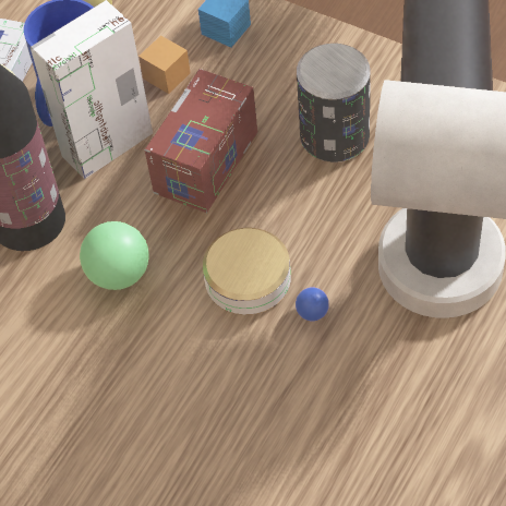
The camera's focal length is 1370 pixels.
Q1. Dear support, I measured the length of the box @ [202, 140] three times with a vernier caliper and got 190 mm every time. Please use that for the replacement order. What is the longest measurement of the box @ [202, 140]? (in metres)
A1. 0.19 metres

